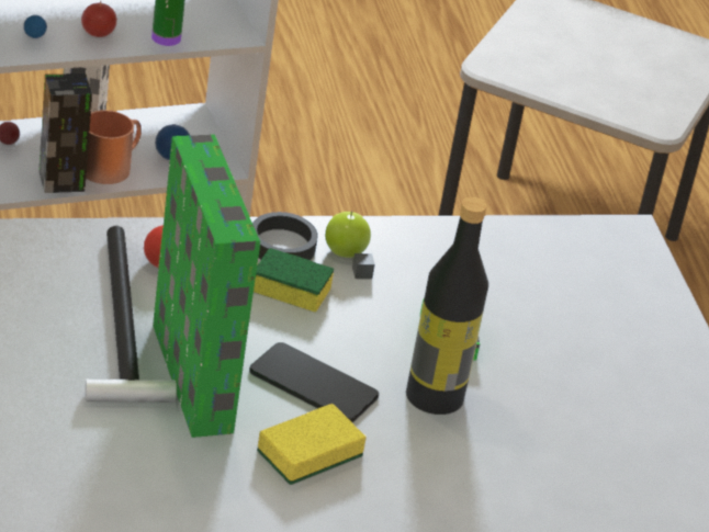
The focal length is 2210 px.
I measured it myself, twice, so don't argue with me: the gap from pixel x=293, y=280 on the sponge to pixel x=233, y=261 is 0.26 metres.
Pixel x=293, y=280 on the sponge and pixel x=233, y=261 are 0.26 metres apart.
